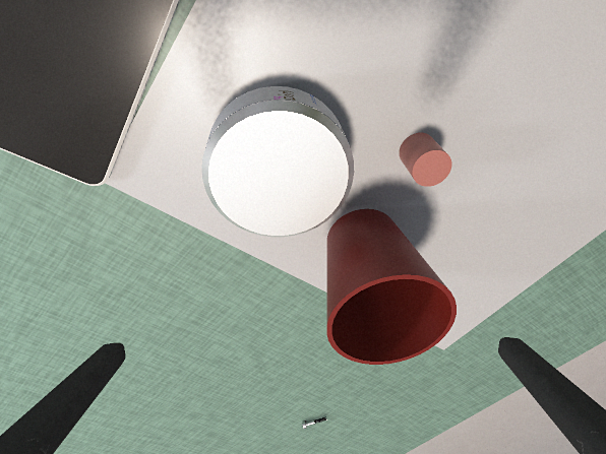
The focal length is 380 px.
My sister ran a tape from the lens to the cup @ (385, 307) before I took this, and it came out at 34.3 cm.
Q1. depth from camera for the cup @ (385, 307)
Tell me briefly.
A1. 34.3 cm.

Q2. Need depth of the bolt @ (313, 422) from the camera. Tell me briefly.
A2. The camera is 54.4 cm from the bolt @ (313, 422).

